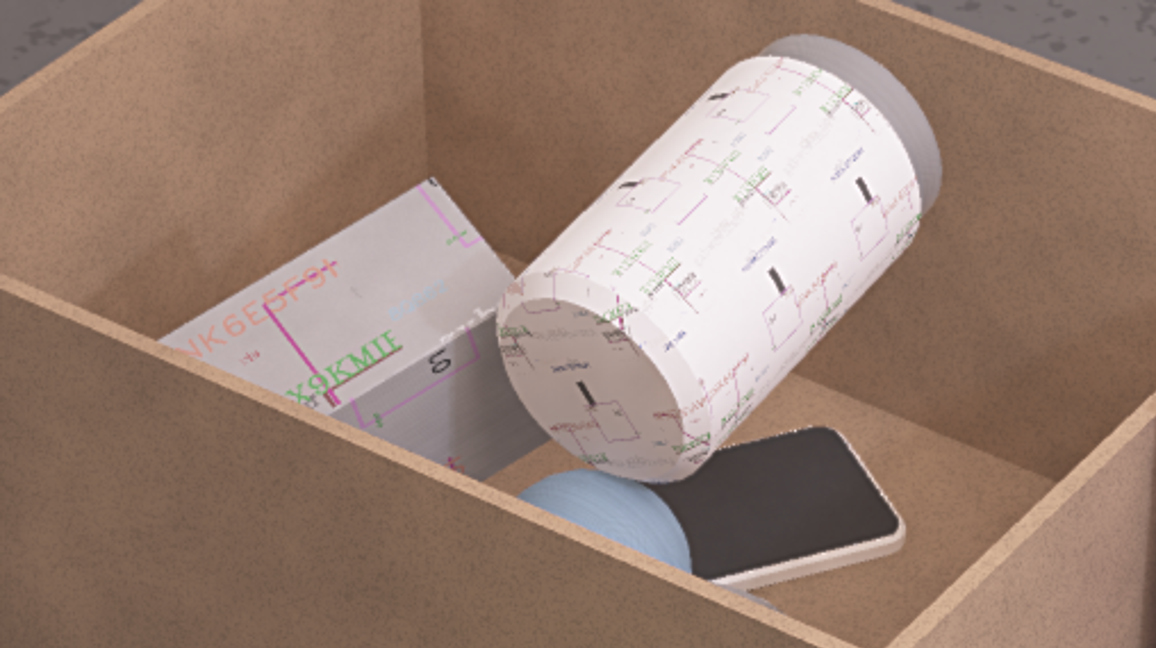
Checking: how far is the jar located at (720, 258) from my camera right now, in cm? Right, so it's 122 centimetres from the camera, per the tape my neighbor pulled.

122 centimetres

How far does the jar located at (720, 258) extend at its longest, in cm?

approx. 13 centimetres

